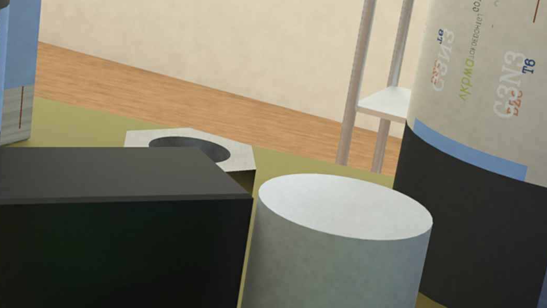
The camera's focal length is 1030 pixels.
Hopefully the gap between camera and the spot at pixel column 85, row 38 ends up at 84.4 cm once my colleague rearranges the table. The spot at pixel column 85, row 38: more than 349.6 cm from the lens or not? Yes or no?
Yes.
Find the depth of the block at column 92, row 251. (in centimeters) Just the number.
20.2
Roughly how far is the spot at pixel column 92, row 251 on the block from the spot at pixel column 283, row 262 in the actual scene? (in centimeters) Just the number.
3.8
